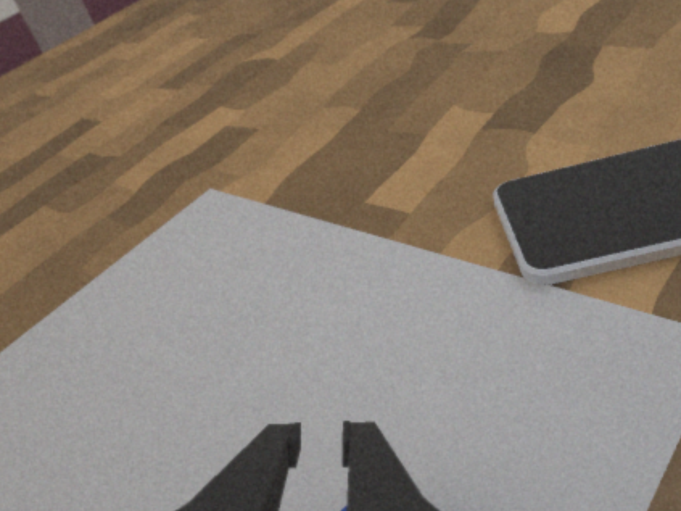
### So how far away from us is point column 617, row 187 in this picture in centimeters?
~28.6 cm.

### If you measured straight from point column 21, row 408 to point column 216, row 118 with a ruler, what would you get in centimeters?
~25.4 cm.

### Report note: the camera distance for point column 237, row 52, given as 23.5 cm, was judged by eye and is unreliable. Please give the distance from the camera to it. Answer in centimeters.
~57.6 cm.

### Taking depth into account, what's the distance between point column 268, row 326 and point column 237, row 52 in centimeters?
~35.8 cm.

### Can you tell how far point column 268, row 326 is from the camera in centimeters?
~29 cm.

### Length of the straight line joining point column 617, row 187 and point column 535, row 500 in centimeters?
~14.9 cm.

